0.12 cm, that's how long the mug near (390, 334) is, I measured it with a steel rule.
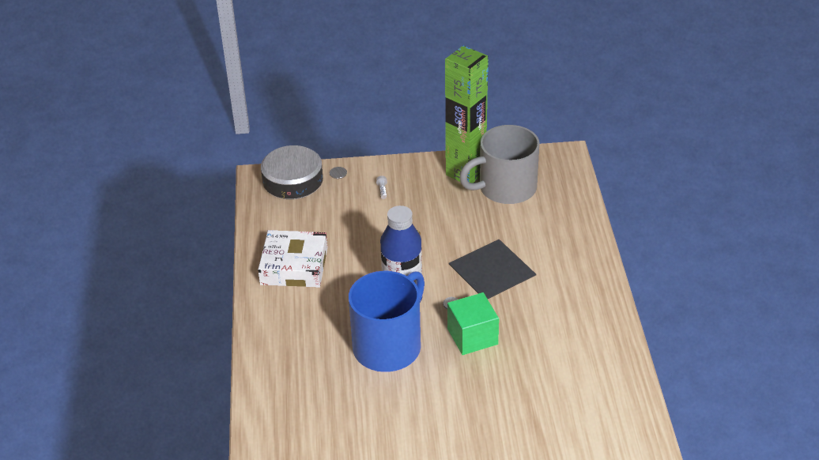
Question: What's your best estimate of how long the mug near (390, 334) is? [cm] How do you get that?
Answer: 0.12 cm can't be right, so I'll go by the picture.
Depth ≈ 152.0 cm
Opposite edges: (386, 271), (386, 371)
Span in the image = 371 - 271 = 100 px
Focal length ≈ 1270 px
Real span = depth · span in the image / focal length = 152.0 · 100 / 1270 = 12.0 cm
